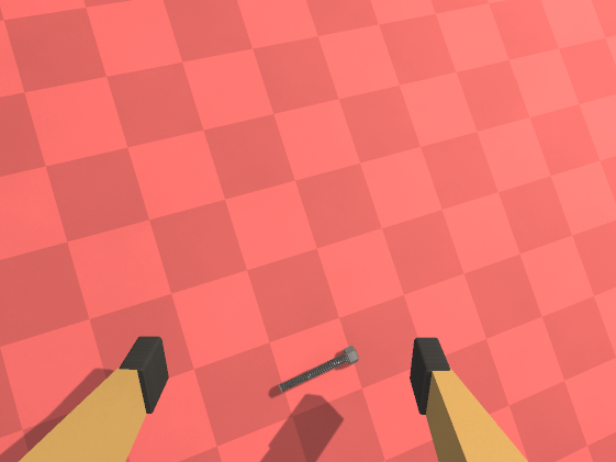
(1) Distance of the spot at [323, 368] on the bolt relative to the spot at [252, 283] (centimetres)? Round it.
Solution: About 4 cm.
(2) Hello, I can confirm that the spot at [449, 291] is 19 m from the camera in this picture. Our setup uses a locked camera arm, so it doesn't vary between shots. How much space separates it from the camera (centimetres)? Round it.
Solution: I think there's been a mix-up: it looks like 19 cm, not 19 m.
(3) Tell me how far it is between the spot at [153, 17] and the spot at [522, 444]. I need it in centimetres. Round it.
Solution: approx 25 cm
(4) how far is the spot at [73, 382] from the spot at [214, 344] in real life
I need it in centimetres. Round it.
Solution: 5 cm or so.
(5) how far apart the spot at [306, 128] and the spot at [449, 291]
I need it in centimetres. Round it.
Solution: About 10 cm apart.
